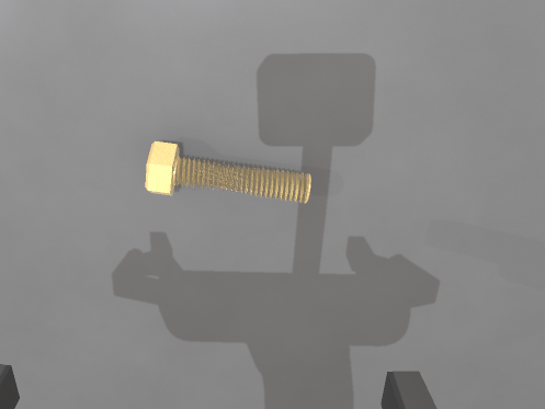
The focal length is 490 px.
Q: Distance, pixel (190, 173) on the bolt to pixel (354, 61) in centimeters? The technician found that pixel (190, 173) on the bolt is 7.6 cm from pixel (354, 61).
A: 7.6 cm
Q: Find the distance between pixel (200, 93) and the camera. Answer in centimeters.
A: Around 19.1 cm
